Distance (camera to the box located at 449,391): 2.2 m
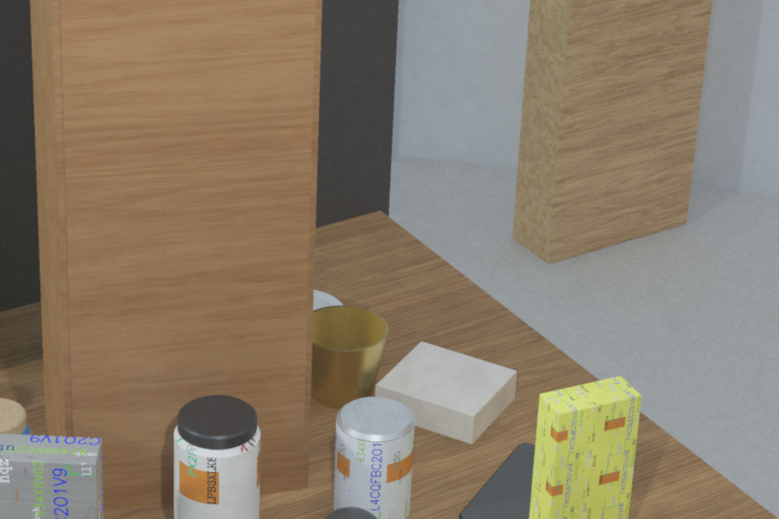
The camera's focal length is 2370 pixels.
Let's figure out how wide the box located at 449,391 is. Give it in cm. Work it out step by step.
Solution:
Distance from the camera = 220.0 cm, as given
Edge pixels: (387, 374), (502, 410)
Size in pixels = sqrt((502 - 387)**2 + (410 - 374)**2) = 121 px
Actual size = distance from the camera * size in pixels / focal length = 220.0 * 121 / 2370 = 11.2 cm
